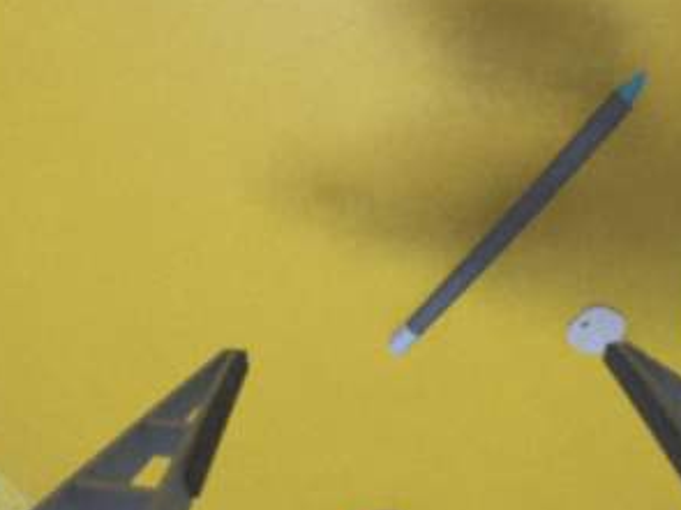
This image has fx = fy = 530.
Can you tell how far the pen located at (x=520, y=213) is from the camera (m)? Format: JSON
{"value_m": 0.176}
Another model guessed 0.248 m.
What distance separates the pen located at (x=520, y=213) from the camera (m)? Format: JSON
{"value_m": 0.176}
